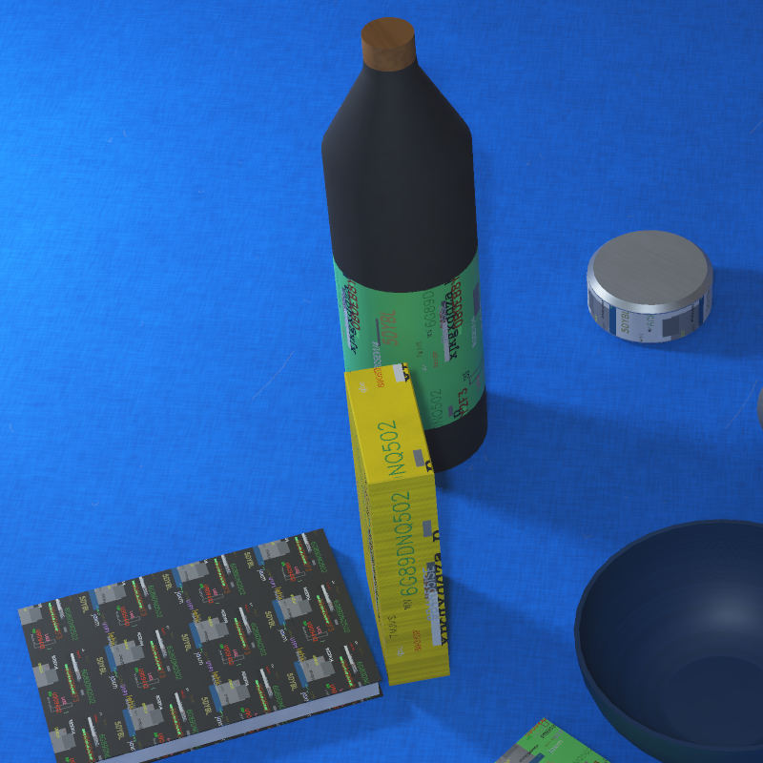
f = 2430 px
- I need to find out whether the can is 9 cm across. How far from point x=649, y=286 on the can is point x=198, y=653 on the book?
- approx 40 cm
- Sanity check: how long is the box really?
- Roughly 19 cm at its longest.
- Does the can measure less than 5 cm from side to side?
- no
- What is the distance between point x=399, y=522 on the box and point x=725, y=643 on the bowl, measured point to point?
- About 23 cm, straight-line.
